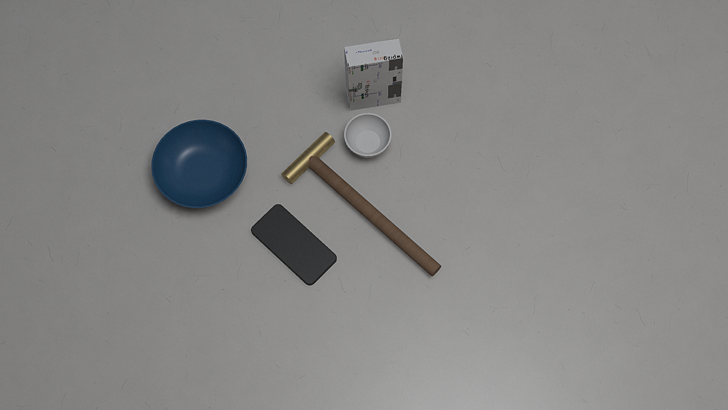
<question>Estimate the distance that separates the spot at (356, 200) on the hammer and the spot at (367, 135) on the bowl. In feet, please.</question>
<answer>0.4 ft</answer>
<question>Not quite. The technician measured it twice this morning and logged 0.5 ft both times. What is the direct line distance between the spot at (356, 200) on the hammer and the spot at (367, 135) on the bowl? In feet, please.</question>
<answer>0.5 ft</answer>
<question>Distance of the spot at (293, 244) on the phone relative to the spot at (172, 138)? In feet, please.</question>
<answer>1.1 ft</answer>
